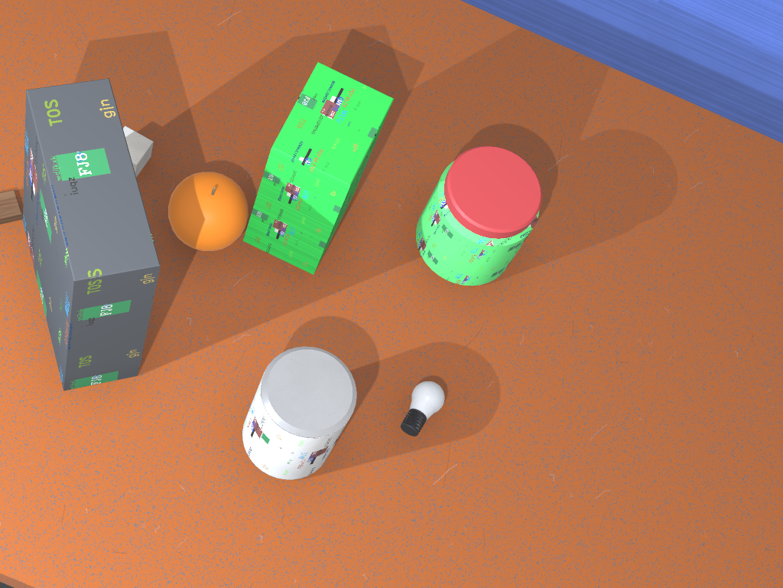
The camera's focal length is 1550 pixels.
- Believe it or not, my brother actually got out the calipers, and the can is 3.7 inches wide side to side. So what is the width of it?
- 3.7 inches
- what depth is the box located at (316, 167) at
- 61.5 inches
